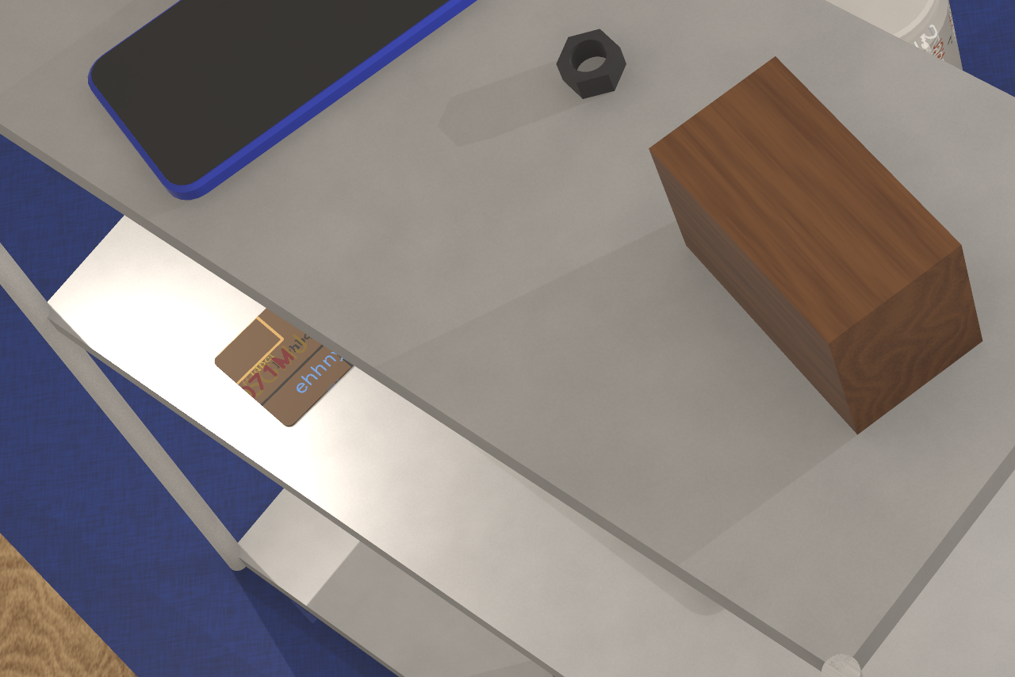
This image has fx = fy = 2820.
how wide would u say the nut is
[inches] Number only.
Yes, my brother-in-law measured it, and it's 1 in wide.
1

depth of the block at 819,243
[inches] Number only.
38.2

